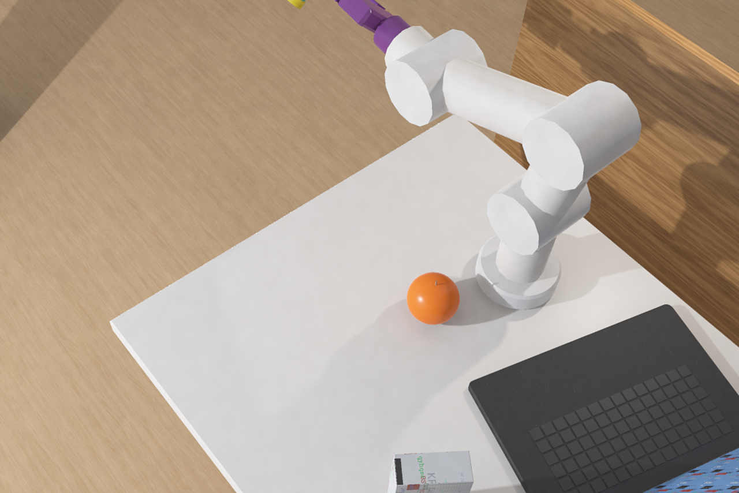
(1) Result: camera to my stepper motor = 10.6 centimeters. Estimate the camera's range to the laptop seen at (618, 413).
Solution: 120.9 centimeters
